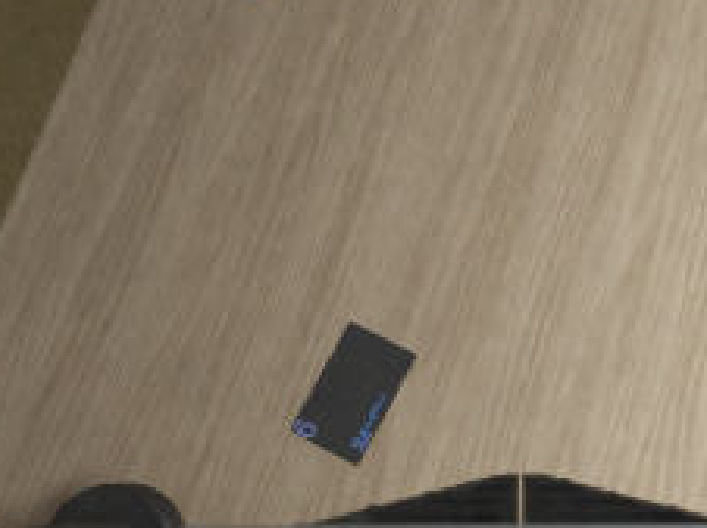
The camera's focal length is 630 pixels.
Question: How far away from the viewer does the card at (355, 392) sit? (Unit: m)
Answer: 0.438 m

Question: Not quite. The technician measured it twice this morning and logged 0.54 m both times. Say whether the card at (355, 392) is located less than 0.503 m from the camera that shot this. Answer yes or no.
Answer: No

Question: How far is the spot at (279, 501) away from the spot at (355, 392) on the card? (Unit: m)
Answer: 0.109 m

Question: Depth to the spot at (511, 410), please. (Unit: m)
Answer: 0.498 m

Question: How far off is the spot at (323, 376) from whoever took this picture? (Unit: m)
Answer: 0.552 m

